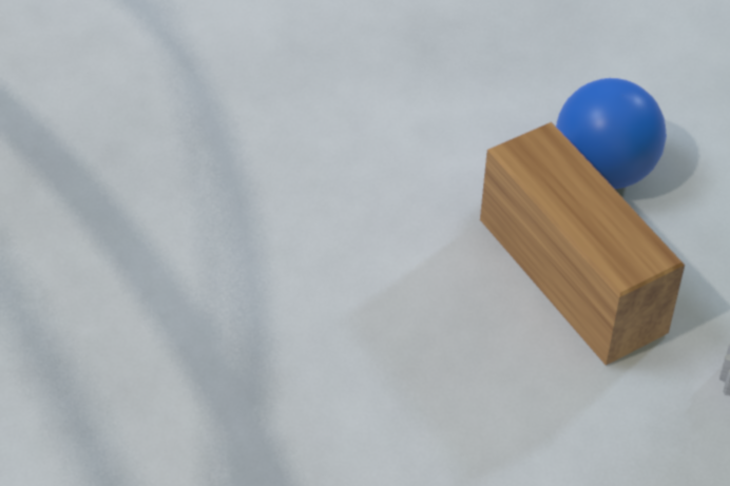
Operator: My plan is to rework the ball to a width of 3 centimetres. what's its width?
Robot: Somewhere near 3.8 centimetres.
